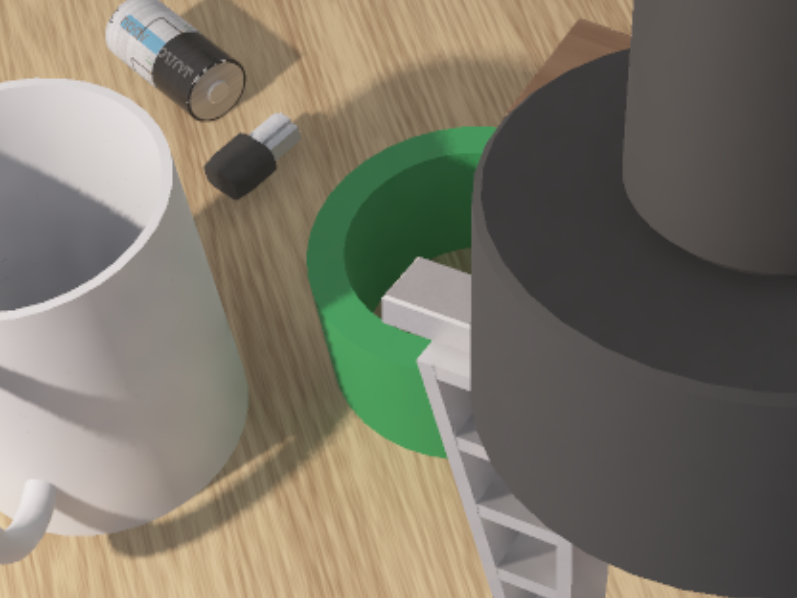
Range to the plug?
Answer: It's about 70cm away.
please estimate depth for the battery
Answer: 71cm, roughly.
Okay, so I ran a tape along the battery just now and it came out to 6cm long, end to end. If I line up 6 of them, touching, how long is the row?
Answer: That comes to 36cm.
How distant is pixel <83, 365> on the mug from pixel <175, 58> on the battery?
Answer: Straight line: 20cm.
